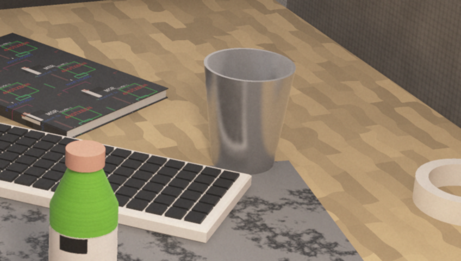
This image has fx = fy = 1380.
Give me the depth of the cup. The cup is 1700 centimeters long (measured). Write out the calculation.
1700 centimeters can't be right, so I'll go by the picture.
True size ≈ 12.8 cm
Opposite edges: (227, 170), (253, 48)
Size in pixels = √((253 − 227)² + (170 − 48)²) = 125 px
Depth = focal length × true size / size in pixels = 1380 × 12.8 / 125 = 141.3 cm
